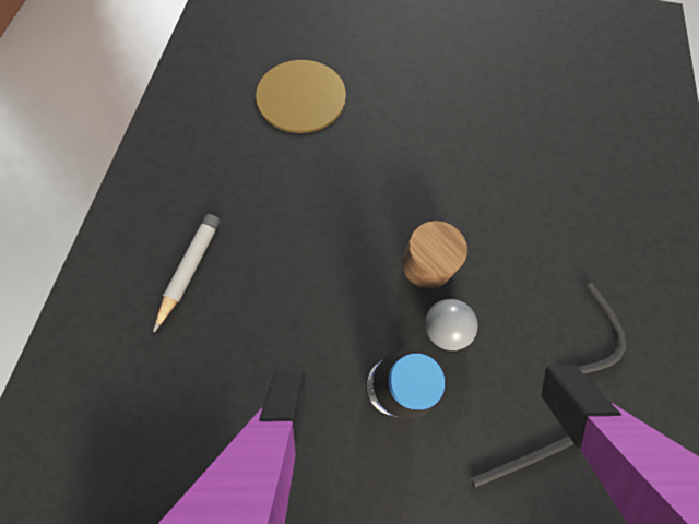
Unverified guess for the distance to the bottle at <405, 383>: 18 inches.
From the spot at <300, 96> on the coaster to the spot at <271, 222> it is 6 inches.
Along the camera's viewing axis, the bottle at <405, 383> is 8 inches out.
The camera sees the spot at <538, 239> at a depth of 15 inches.
